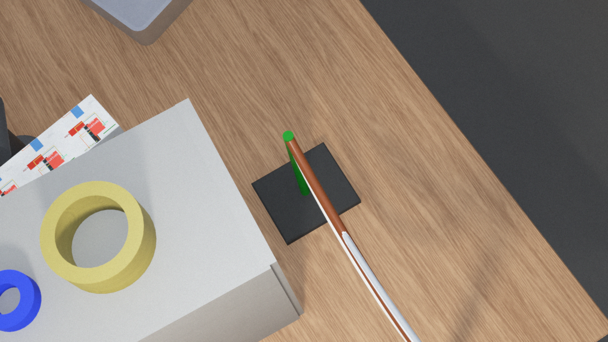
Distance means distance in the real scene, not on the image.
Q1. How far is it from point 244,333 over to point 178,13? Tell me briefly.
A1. 52.7cm

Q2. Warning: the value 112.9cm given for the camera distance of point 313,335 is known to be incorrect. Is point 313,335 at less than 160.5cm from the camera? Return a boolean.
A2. True

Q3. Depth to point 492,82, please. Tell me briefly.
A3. Around 152.1cm.

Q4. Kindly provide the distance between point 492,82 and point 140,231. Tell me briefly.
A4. Estimated: 87.2cm.

